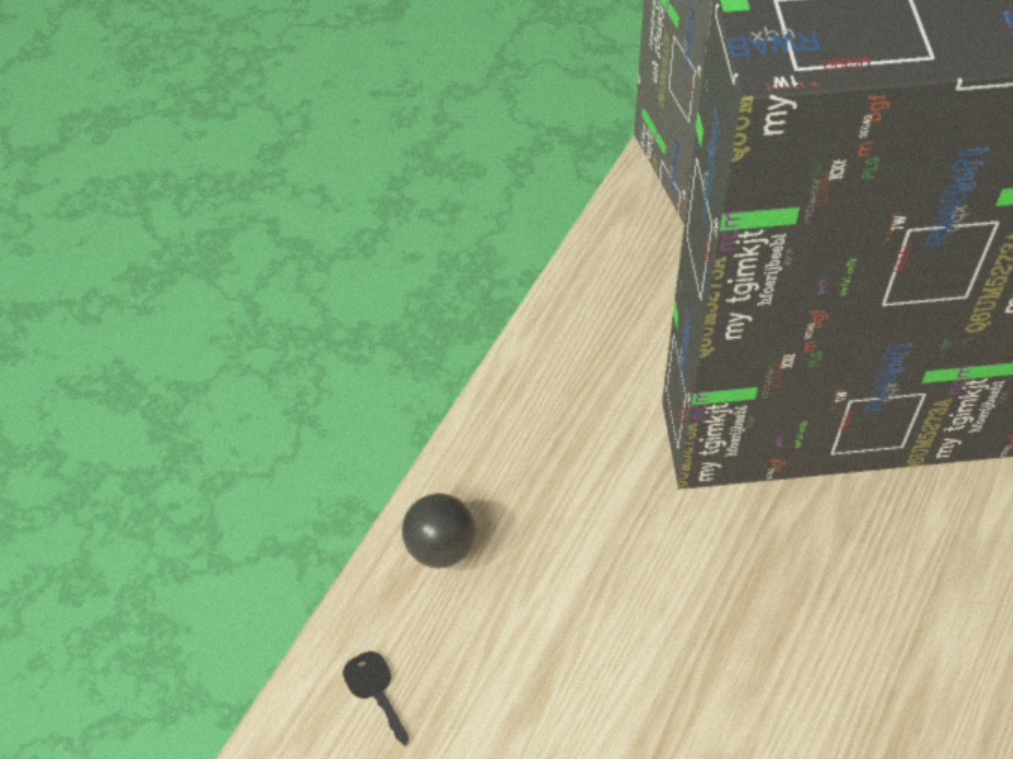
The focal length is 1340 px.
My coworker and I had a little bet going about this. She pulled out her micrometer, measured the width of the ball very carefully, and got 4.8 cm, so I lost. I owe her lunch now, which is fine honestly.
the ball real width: 4.8 cm.
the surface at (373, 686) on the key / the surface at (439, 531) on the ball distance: 10.7 cm.
